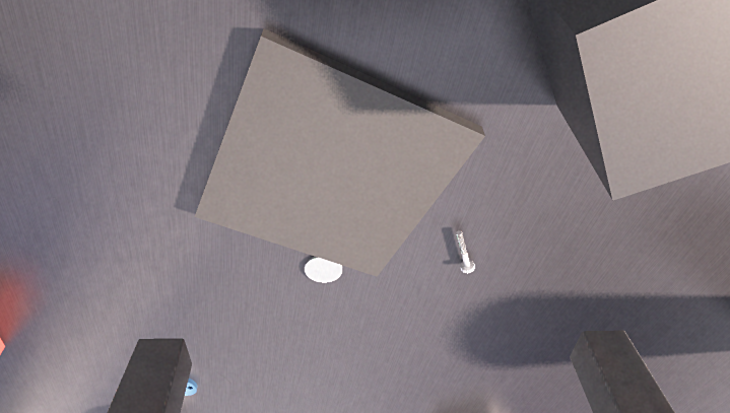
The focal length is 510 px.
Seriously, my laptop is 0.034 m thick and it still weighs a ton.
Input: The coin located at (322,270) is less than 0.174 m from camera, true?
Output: No.
